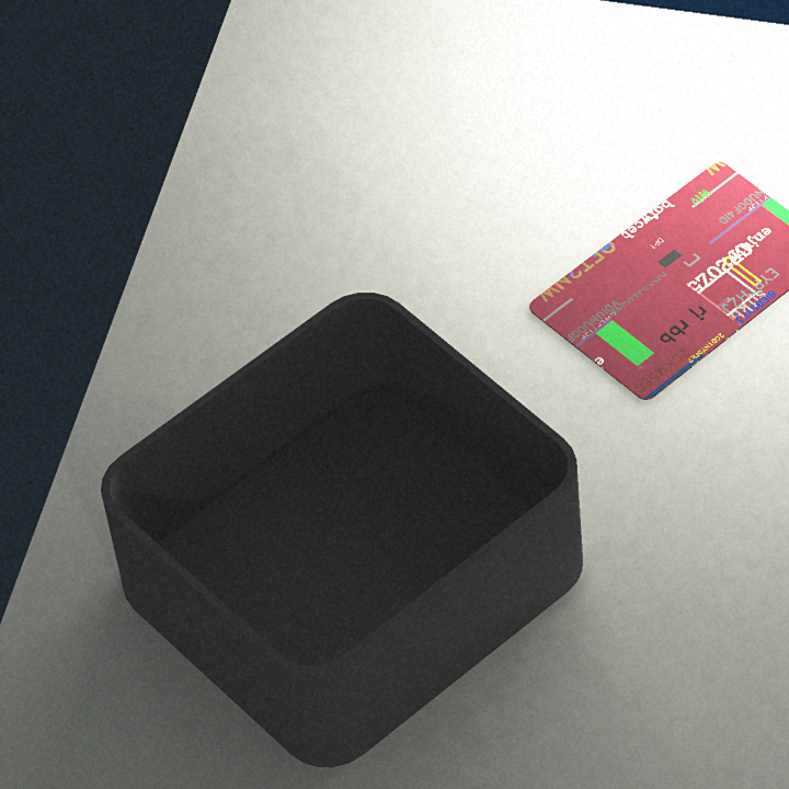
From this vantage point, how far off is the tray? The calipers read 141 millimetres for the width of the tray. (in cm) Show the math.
True span = 14.1 cm (your figure)
Edge pixels: (182, 652), (507, 393)
Span in the image = √((507 - 182)² + (652 - 393)²) = 416 px
Focal length ≈ 3750 px
Depth = focal length · true span / span in the image = 3750 · 14.1 / 416 = 127.1 cm
